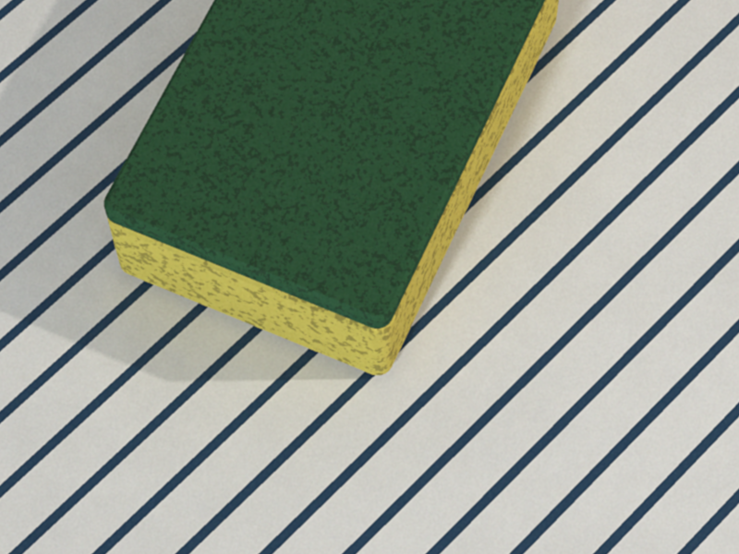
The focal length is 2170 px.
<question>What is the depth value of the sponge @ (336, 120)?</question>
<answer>19 inches</answer>
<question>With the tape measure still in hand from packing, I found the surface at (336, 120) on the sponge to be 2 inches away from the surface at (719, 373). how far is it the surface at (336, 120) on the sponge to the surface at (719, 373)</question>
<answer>2 inches</answer>
